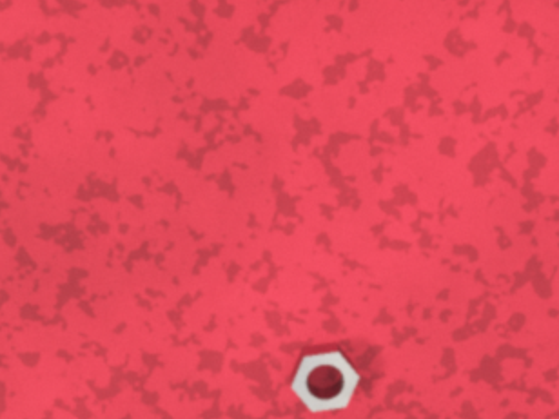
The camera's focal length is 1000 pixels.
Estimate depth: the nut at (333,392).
0.272 m.

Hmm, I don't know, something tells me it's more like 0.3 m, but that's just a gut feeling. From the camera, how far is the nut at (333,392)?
0.272 m.

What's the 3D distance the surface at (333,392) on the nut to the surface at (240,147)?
0.071 m.

